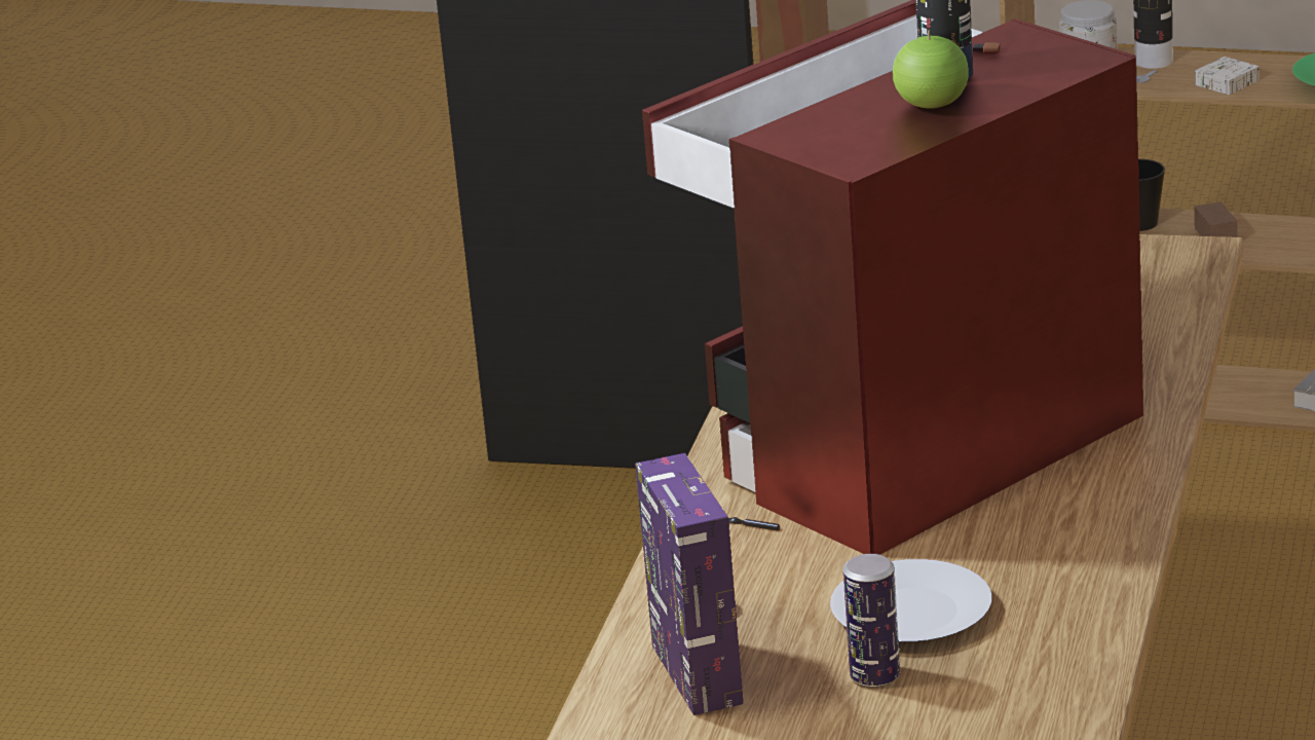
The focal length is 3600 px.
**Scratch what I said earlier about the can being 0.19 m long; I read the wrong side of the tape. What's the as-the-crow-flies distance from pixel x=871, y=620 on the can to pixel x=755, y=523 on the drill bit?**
Around 0.39 m, point to point.

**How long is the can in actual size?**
0.14 m end to end.

